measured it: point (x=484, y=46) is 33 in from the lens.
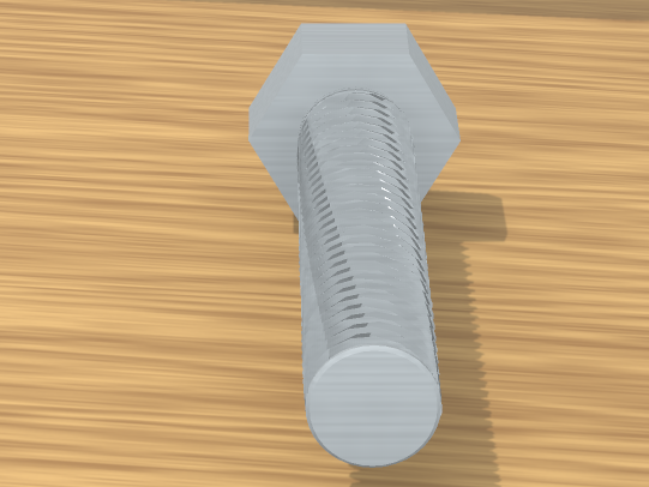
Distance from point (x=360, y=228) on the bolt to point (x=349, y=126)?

2.3 in

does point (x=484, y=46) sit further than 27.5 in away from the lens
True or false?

True.

